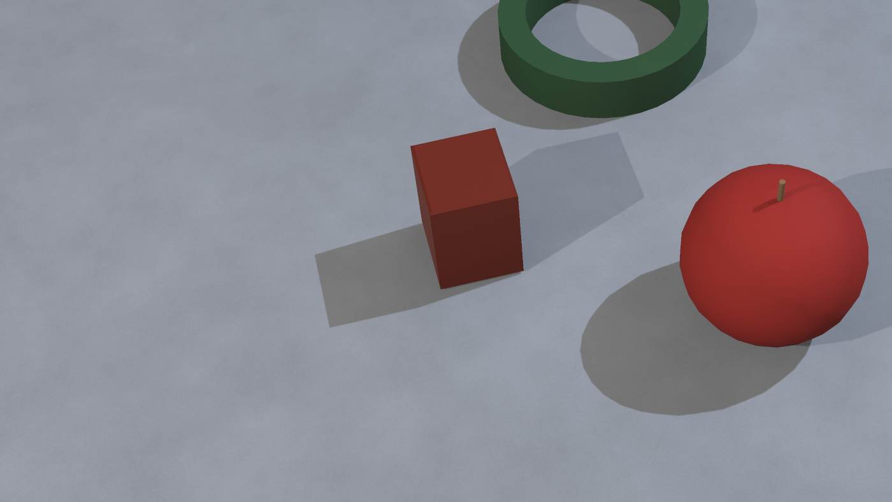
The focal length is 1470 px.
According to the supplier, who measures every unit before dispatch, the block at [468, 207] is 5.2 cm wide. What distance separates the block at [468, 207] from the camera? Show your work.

Real size ≈ 5.2 cm (as stated)
Edge pixels: (422, 218), (517, 197)
Size in the image = √((517 - 422)² + (218 - 197)²) = 97 px
Depth = focal length × real size / size in the image = 1470 × 5.2 / 97 = 78.8 cm
